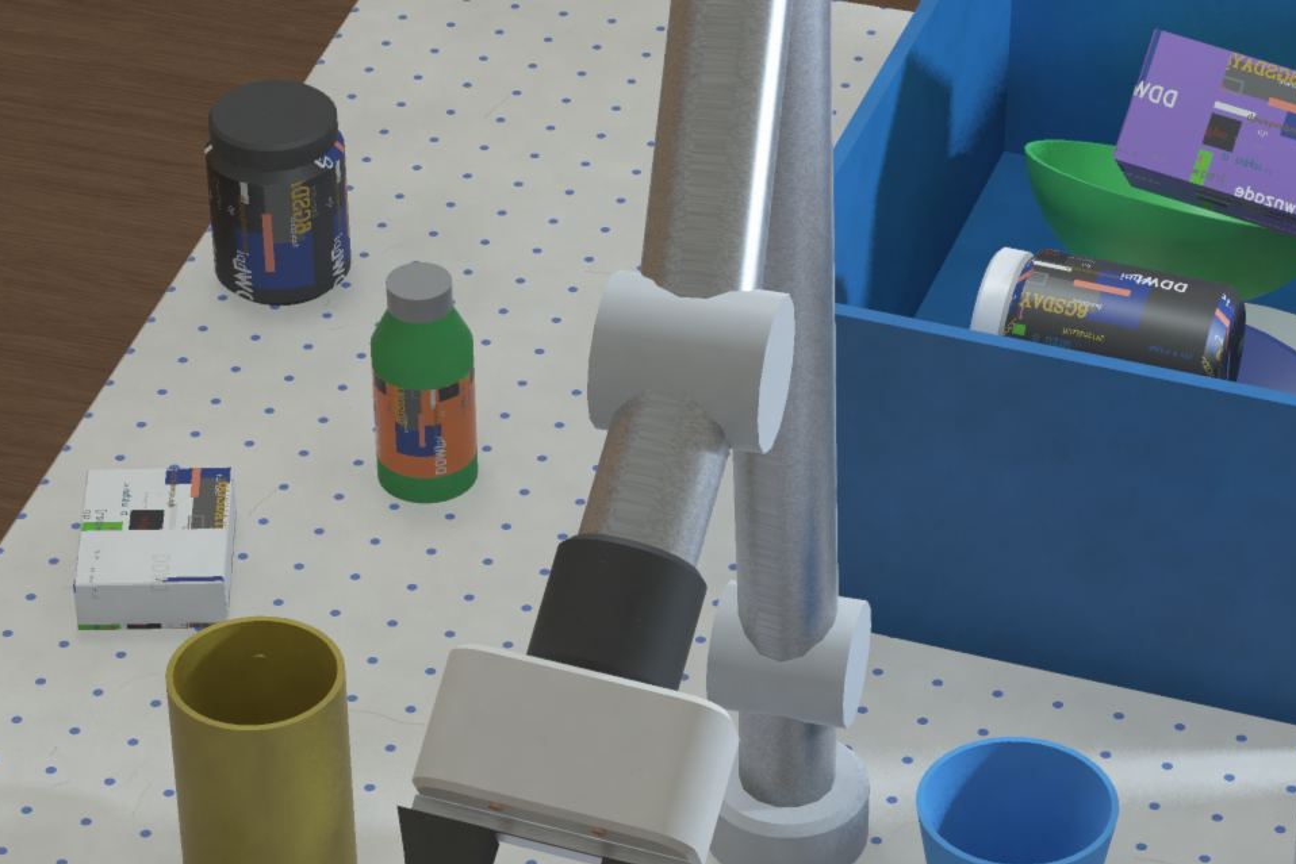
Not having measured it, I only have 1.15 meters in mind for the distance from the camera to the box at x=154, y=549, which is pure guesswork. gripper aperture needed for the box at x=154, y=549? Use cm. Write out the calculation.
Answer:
Distance from the camera ~ 207.8 cm
Endpoints: (77, 548), (233, 548)
Size in pixels = 233 - 77 = 156 px
Focal length ~ 4630 px
Physical size = distance from the camera * size in pixels / focal length = 207.8 * 156 / 4630 = 7.0 cm
